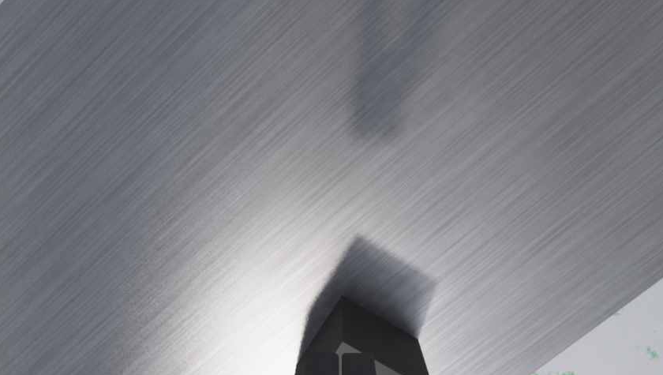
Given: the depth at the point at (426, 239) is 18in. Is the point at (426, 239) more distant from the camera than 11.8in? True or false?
True.

